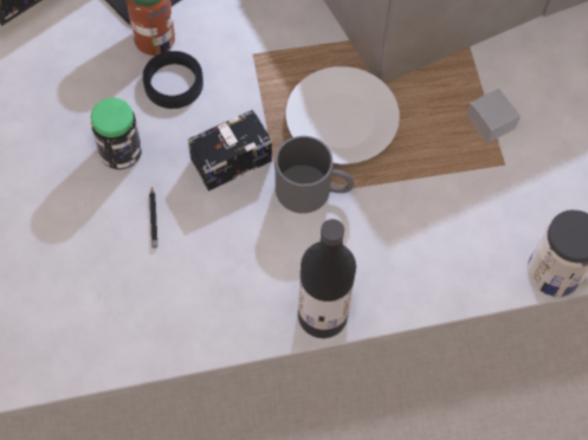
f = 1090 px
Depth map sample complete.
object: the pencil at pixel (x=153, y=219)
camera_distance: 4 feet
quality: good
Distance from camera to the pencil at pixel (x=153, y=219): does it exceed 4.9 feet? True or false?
false

